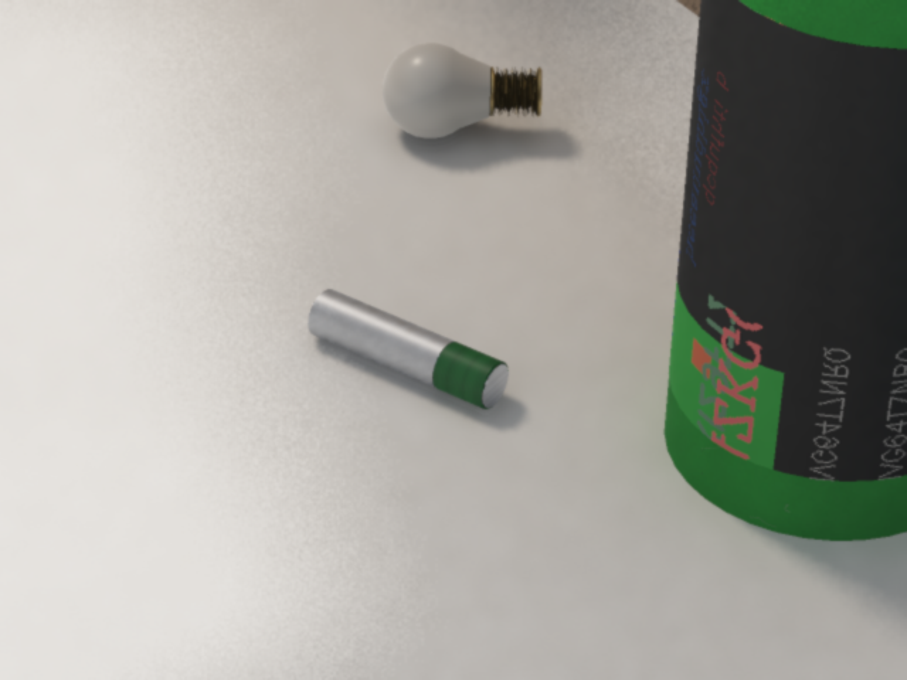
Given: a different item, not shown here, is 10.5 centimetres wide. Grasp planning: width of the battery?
1 centimetre.

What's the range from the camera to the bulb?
65.5 centimetres.

